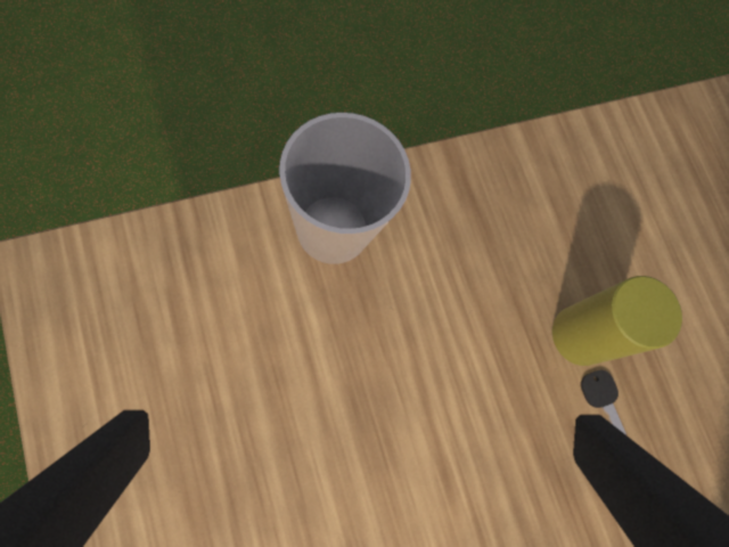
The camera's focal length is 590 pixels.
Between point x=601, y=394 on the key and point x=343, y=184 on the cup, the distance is 23.5 cm.
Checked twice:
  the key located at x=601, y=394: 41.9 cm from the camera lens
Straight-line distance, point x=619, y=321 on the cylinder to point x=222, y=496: 26.4 cm.
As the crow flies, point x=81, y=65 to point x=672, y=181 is 135.4 cm.
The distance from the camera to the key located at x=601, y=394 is 41.9 cm.
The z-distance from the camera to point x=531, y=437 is 40.8 cm.
